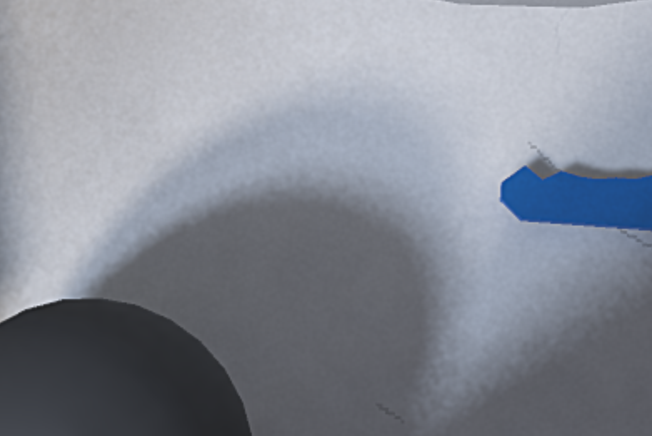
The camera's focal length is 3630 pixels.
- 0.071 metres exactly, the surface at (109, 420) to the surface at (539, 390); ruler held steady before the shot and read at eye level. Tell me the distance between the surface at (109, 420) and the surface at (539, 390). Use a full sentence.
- Between the surface at (109, 420) and the surface at (539, 390), the distance is 0.071 metres.
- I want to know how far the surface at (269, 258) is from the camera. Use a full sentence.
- The camera sees the surface at (269, 258) at a depth of 0.488 metres.
